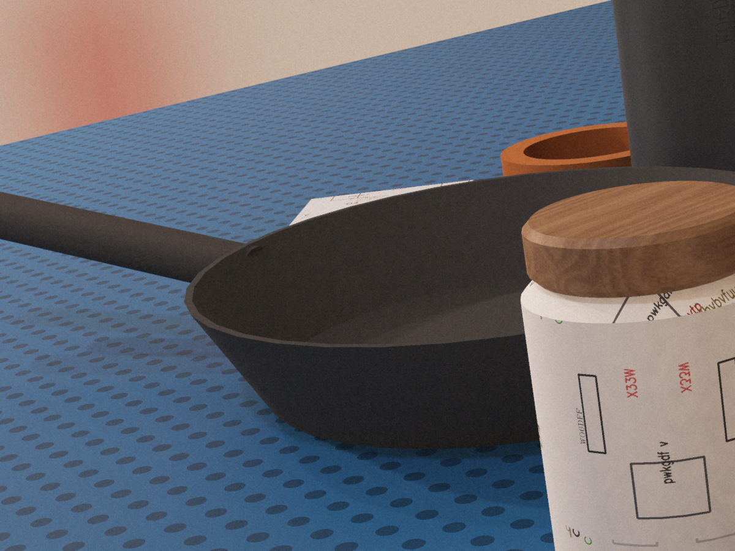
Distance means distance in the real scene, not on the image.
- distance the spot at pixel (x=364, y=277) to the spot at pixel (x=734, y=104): 0.187 m
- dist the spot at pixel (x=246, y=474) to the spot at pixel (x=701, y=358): 0.208 m
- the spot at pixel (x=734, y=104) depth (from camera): 0.748 m
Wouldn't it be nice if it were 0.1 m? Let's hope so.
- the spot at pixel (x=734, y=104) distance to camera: 0.748 m
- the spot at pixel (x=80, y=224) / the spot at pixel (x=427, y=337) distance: 0.17 m
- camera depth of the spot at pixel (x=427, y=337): 0.666 m
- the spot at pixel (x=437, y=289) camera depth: 0.728 m
